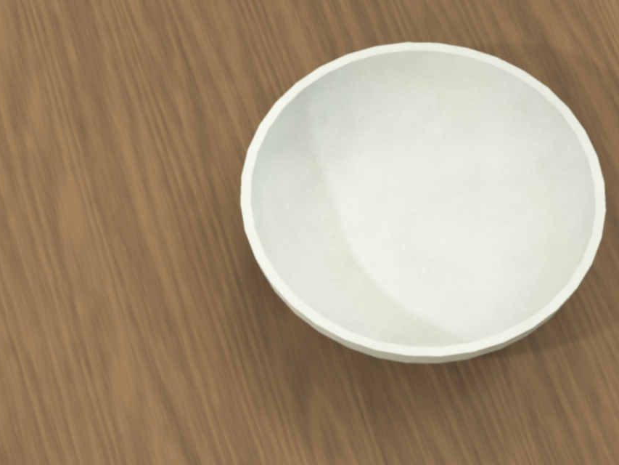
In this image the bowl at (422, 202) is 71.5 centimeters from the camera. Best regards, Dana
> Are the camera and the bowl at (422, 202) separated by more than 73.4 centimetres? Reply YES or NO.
NO
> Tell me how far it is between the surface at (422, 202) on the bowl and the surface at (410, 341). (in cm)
approx. 5 centimetres
